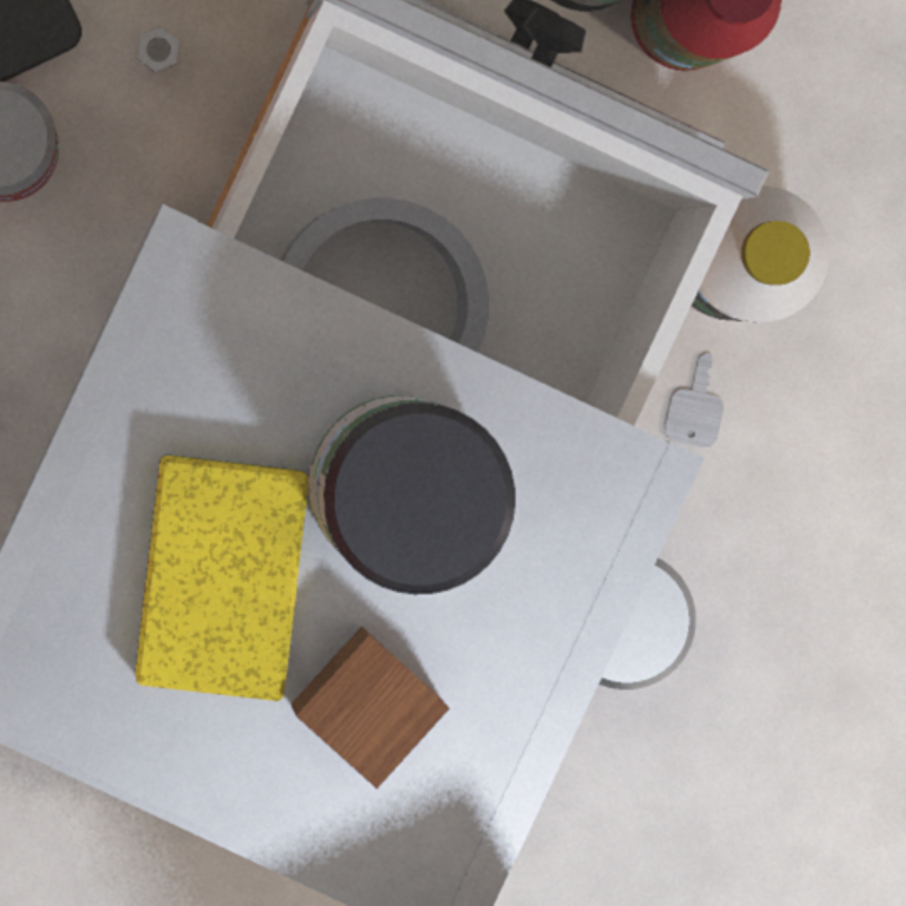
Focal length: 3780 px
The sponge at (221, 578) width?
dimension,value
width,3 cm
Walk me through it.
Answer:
Physical span ≈ 3.0 cm (your figure)
Answer: 3.0 cm
